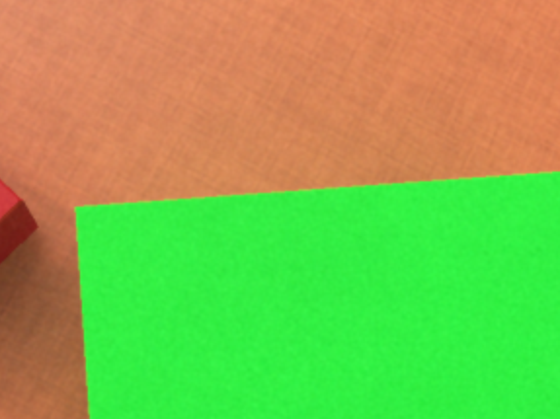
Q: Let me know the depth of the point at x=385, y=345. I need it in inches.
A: 7.4 in
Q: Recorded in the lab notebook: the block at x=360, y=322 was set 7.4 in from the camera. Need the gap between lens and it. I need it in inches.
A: 7.4 in
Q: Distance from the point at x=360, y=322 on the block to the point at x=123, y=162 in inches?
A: 3 in
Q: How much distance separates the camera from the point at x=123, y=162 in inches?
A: 9.5 in
